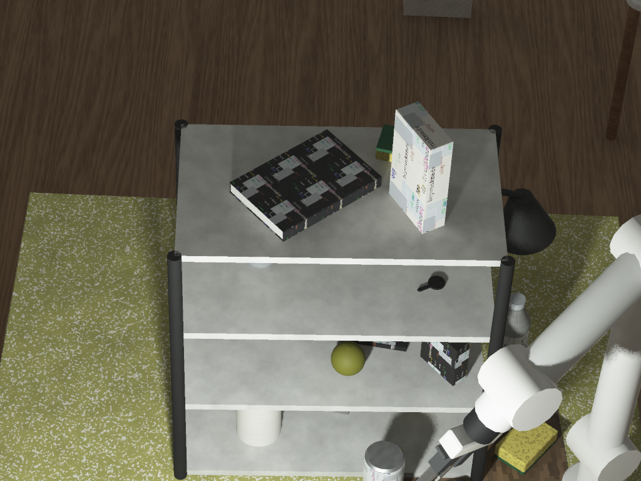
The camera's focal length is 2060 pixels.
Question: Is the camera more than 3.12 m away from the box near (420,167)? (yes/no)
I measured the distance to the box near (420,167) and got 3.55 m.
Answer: Yes

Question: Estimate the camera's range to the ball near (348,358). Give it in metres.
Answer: 3.9 m

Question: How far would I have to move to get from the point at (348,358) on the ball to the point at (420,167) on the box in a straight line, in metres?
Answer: 0.51 m

